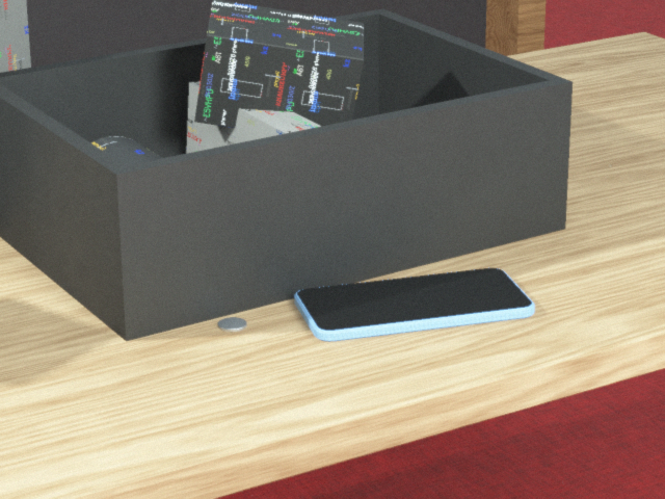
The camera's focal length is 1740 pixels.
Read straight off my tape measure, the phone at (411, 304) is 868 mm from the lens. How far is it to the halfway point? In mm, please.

434 mm

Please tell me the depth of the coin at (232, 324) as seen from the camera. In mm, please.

857 mm

